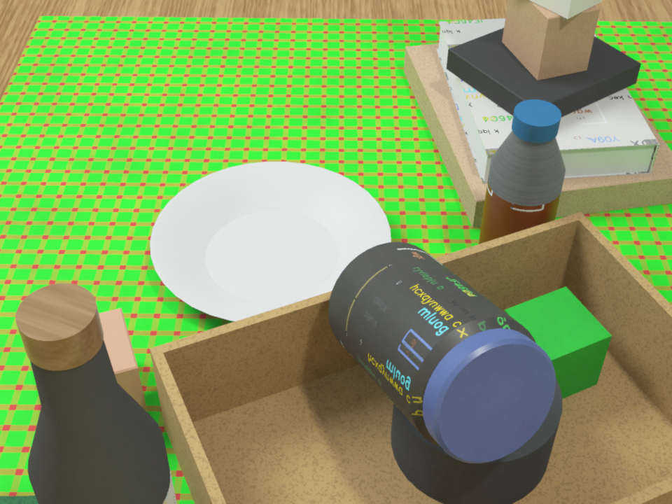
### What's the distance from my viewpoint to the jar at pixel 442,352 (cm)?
46

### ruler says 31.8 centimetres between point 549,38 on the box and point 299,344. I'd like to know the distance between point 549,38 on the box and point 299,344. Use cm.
31.8

